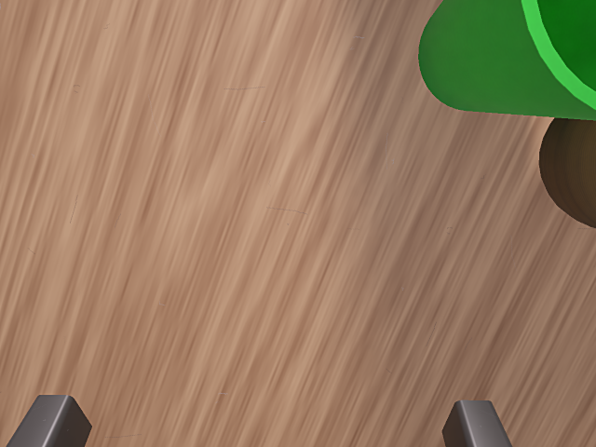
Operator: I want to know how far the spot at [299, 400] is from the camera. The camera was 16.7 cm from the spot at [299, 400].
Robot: It's 16.7 cm away.
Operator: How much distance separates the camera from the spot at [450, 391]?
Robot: The camera is 16.9 cm from the spot at [450, 391].
